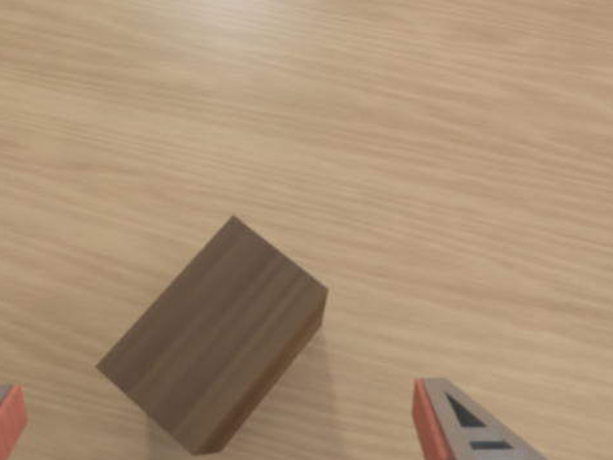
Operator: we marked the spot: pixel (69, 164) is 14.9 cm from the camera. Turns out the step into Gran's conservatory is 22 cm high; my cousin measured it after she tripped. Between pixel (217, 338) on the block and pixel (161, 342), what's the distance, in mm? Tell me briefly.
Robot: Straight line: 9 millimeters.
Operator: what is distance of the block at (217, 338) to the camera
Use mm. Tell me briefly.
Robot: That's 101 millimeters.
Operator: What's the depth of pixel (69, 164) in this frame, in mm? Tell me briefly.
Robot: 149 millimeters, going by the figure you gave.
